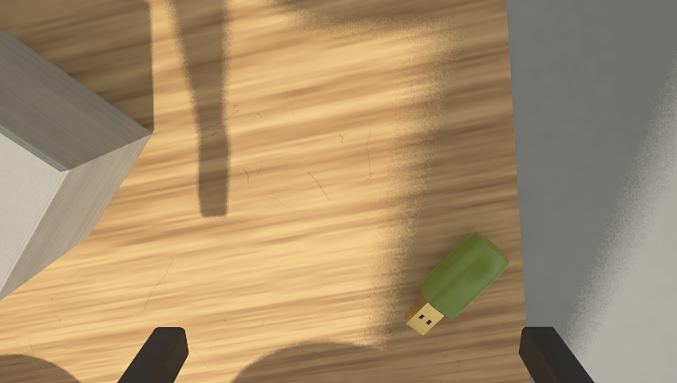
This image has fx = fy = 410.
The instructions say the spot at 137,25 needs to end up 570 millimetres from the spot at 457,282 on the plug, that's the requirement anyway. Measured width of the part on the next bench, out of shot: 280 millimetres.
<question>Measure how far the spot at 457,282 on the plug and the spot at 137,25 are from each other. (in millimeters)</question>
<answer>Around 126 millimetres.</answer>
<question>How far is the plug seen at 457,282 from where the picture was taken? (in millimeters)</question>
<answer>Around 133 millimetres.</answer>
